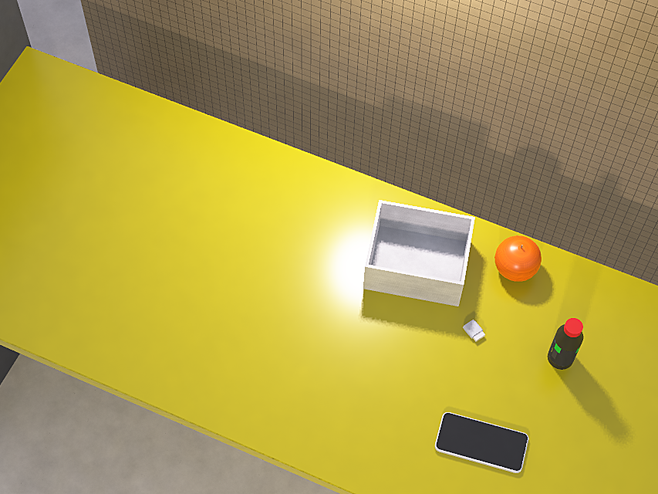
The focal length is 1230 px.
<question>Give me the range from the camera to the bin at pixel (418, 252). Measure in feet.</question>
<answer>7.4 feet.</answer>
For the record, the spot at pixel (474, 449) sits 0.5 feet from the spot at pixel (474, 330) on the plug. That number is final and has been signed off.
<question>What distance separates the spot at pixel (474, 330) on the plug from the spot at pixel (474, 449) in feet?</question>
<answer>0.5 feet.</answer>
